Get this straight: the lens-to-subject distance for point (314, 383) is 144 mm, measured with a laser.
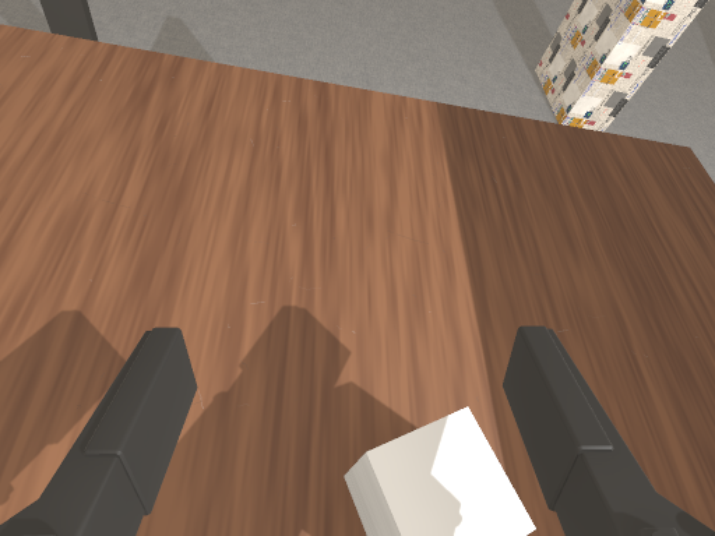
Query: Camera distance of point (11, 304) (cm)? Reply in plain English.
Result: 13.9 cm.
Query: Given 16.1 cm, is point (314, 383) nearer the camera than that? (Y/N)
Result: Y.
